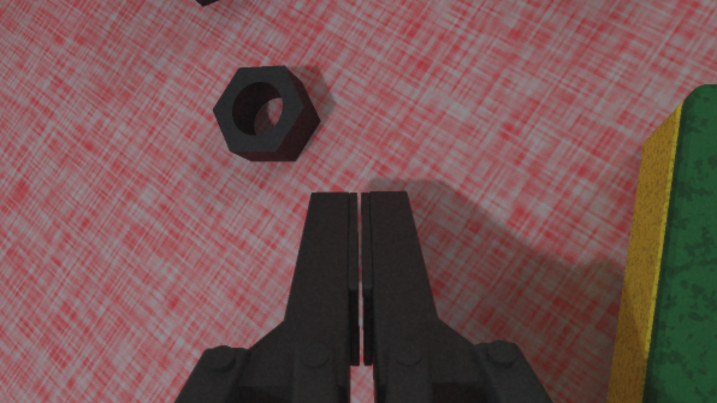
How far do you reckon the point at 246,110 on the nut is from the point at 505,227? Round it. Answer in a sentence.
That's roughly 8 cm.
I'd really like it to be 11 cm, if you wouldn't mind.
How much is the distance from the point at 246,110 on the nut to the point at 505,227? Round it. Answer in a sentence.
It comes to 8 cm.
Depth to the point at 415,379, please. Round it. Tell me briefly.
Depth: 8 cm.
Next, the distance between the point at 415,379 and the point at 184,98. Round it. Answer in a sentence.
My estimate is 13 cm.
